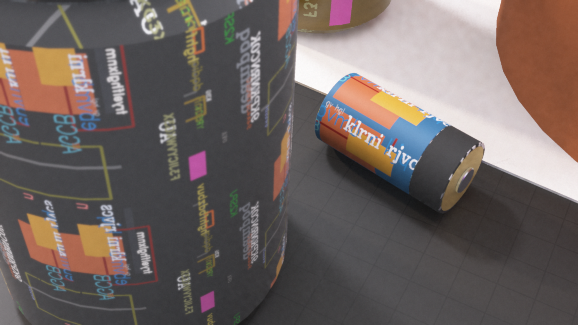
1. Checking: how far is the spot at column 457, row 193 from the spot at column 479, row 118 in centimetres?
5 centimeters
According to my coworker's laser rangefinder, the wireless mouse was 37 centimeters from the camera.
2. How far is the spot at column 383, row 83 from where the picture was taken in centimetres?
30 centimeters
